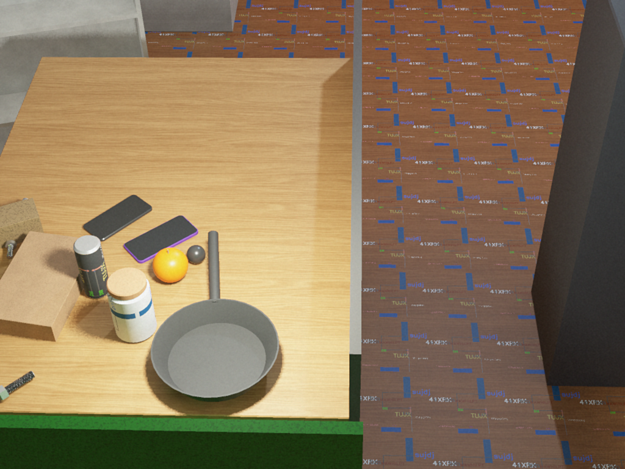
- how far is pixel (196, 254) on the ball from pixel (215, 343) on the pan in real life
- ~22 cm
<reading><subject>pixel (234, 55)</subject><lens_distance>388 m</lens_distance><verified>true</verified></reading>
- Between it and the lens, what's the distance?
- I think there's been a mix-up: it looks like 388 cm, not 388 m.
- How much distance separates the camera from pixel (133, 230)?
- ~215 cm
